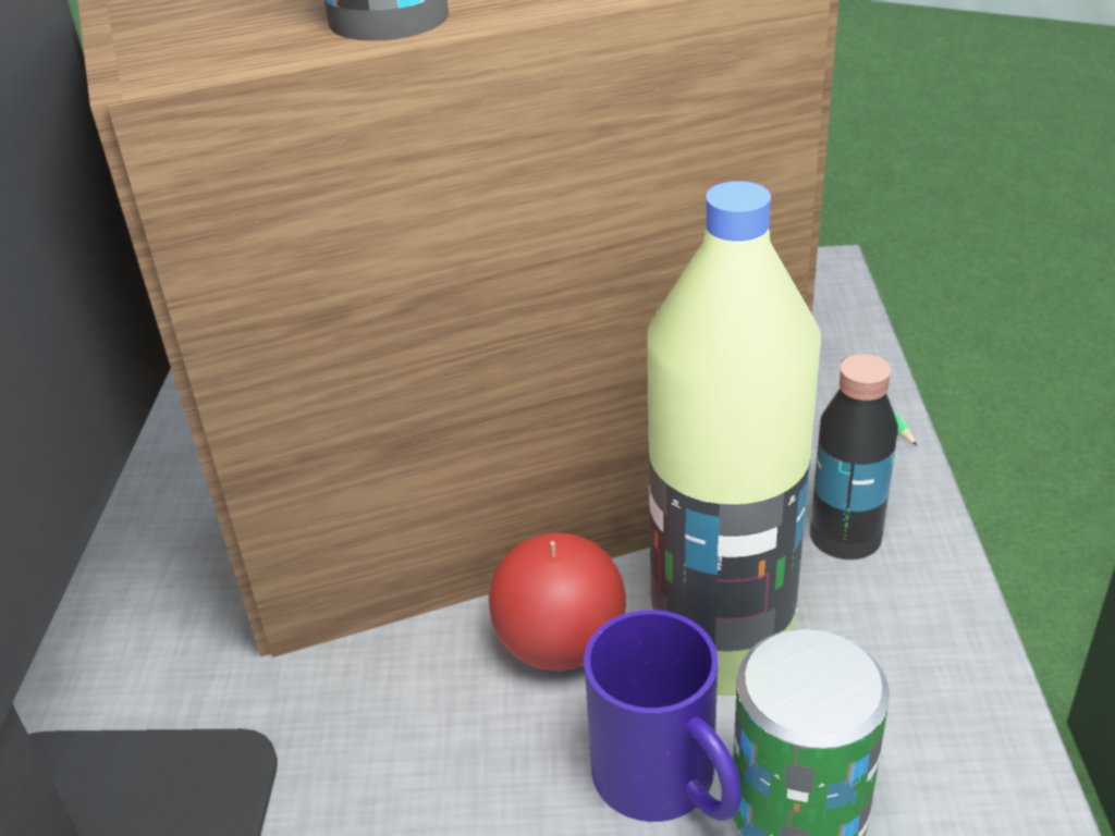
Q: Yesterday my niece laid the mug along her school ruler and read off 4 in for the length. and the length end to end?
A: 4 in
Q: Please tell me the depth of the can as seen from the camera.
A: 20 in
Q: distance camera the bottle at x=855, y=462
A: 27 in
